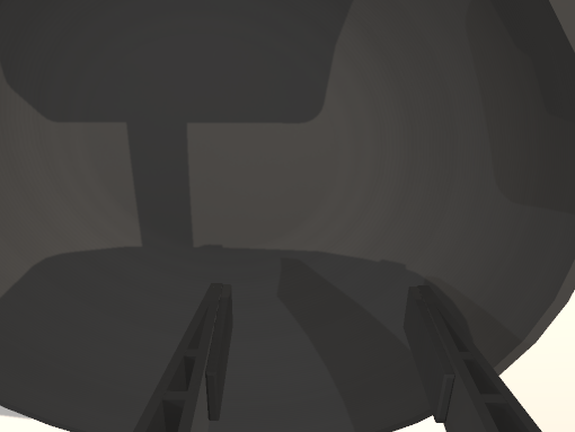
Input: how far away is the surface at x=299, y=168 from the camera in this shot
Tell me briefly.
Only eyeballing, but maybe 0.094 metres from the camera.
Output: Along the camera's viewing axis, the surface at x=299, y=168 is 0.14 metres out.
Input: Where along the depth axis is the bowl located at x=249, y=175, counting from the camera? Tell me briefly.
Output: Seen from the camera, the bowl located at x=249, y=175 lies at a depth of 0.142 metres.
